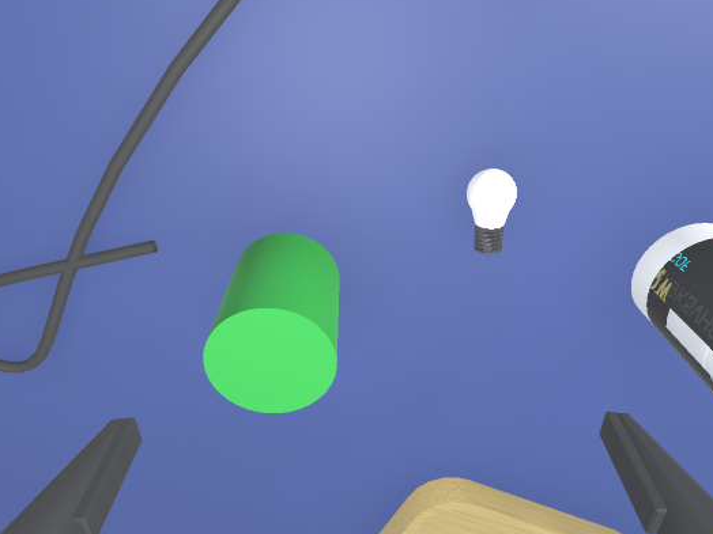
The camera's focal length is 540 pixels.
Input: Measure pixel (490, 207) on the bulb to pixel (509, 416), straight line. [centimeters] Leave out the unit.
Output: 13.2
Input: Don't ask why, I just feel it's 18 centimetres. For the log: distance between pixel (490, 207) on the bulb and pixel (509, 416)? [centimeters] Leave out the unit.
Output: 13.2
